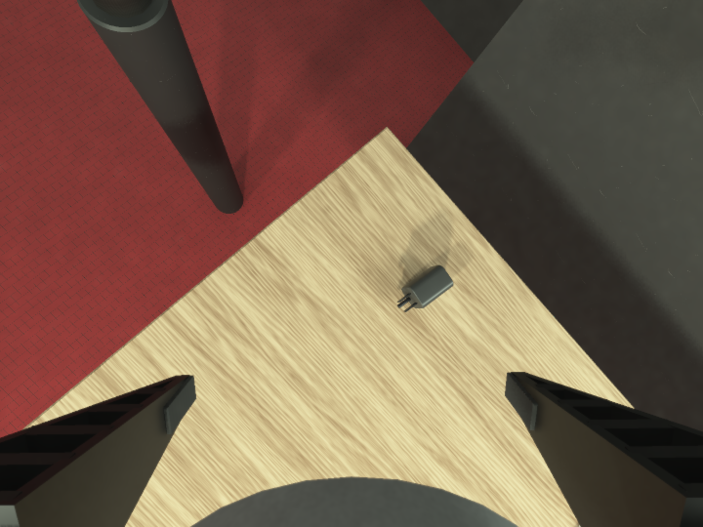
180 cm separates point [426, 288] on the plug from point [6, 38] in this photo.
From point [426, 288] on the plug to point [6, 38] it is 180 cm.
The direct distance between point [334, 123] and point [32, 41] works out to 114.2 cm.
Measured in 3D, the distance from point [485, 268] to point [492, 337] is 10.3 cm.
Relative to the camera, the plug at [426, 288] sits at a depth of 47.3 cm.
